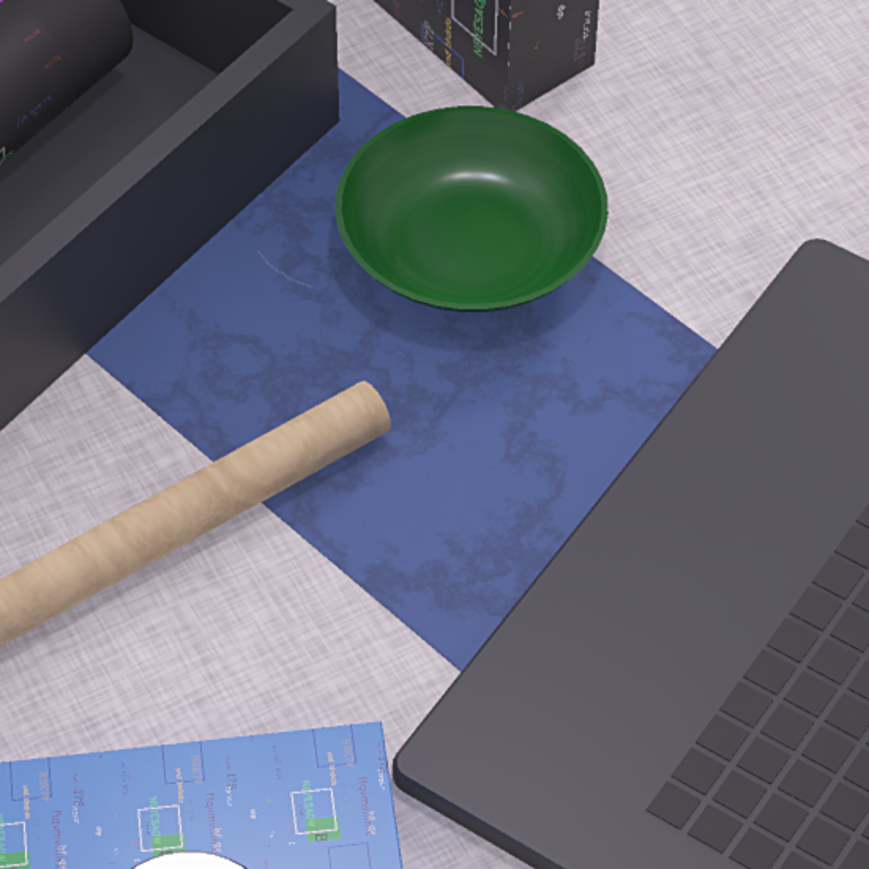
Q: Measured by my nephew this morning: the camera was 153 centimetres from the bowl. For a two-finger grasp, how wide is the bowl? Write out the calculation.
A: Distance = 153.0 cm (from the question)
Opposite edges: (336, 208), (607, 208)
Size in the image = 607 - 336 = 271 px
Focal length ≈ 2870 px
Actual size = distance × size in the image / focal length = 153.0 × 271 / 2870 = 14.4 cm
